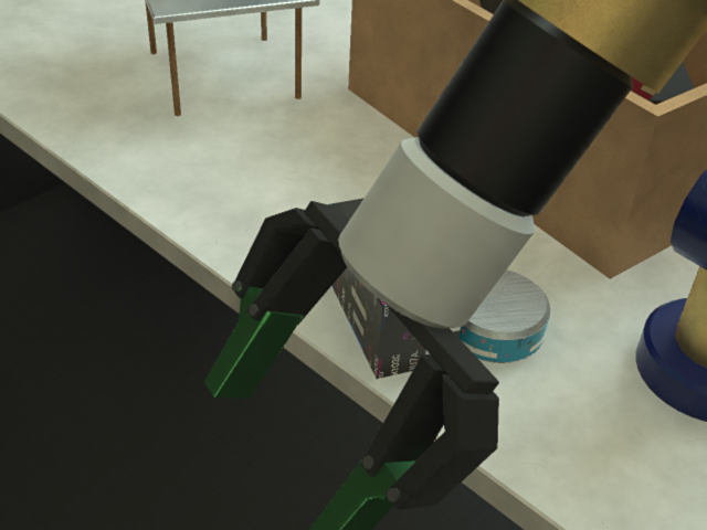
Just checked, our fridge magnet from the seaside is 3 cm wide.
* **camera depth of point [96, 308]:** 197.9 cm
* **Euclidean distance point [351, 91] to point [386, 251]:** 78.6 cm
